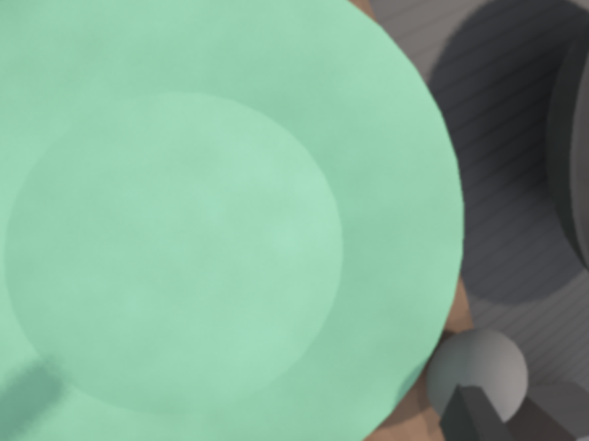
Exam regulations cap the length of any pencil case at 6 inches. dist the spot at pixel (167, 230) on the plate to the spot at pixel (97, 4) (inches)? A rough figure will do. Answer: 3 inches
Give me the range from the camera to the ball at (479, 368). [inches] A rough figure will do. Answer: 7 inches
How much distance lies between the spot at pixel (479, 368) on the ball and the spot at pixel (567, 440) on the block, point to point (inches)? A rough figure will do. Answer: 3 inches
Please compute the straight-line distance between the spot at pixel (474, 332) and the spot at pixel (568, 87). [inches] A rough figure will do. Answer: 4 inches
